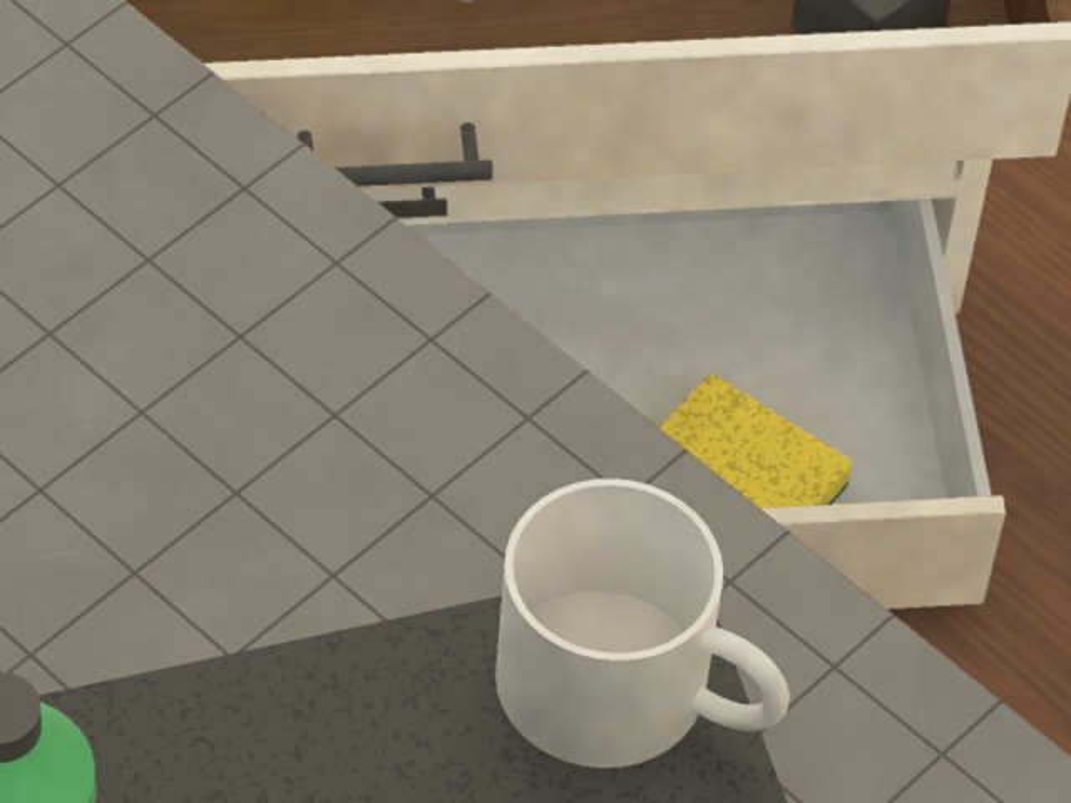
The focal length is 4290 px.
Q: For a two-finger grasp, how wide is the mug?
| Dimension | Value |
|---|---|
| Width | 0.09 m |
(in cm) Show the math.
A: Physical size ≈ 9.0 cm, as given
No estimate is needed, so the answer is 9.0 cm.
